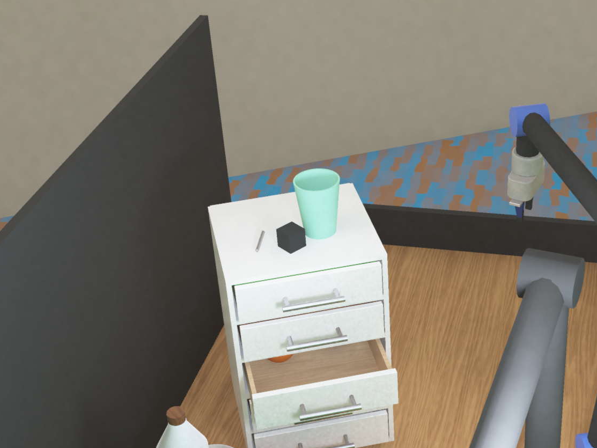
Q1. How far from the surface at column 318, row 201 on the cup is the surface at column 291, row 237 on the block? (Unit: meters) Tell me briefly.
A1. My estimate is 0.08 metres.

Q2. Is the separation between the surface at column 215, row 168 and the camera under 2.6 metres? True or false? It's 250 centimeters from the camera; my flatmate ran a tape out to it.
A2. True.

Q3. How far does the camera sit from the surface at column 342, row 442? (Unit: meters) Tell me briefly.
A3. It's 1.95 metres away.

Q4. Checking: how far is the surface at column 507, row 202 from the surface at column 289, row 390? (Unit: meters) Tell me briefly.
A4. I get 2.71 metres.

